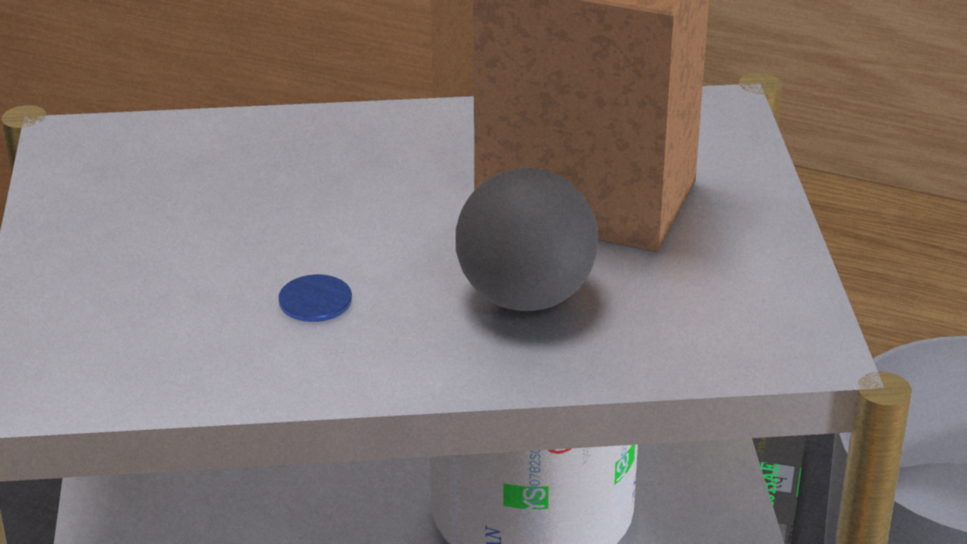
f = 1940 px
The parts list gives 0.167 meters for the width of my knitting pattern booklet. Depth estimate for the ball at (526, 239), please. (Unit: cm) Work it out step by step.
Actual span ≈ 4.2 cm
Edges: (455, 239), (597, 239)
Span in the image = 597 - 455 = 142 px
Distance from the camera = focal length * actual span / span in the image = 1940 * 4.2 / 142 = 57.4 cm
